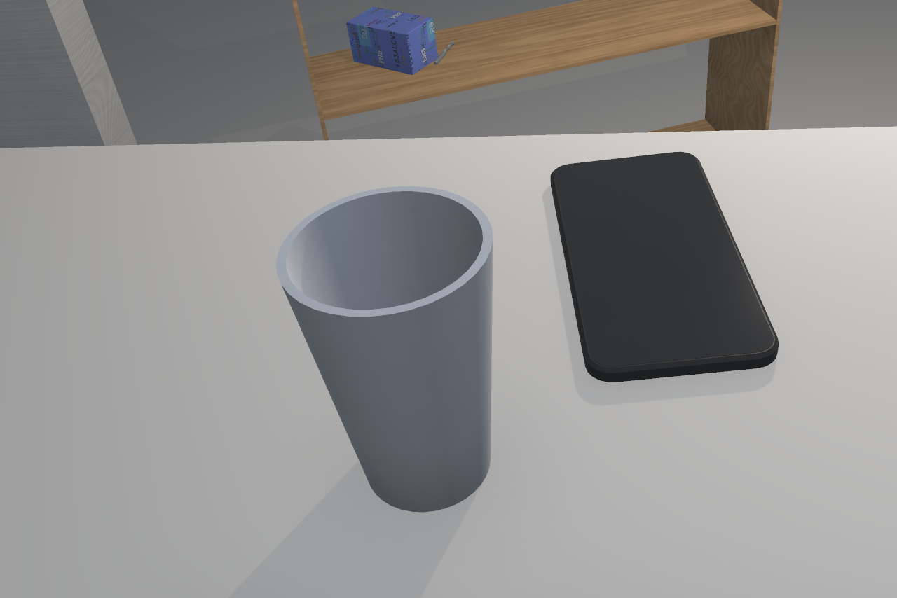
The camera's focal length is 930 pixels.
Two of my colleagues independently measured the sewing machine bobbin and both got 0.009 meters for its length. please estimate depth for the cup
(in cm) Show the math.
Actual size: about 5.6 cm
Endpoints: (325, 383), (491, 310)
Size in pixels = sqrt((491 - 325)^2 + (383 - 310)^2) = 181 px
Depth = focal length * actual size / size in pixels = 930 * 5.6 / 181 = 28.8 cm
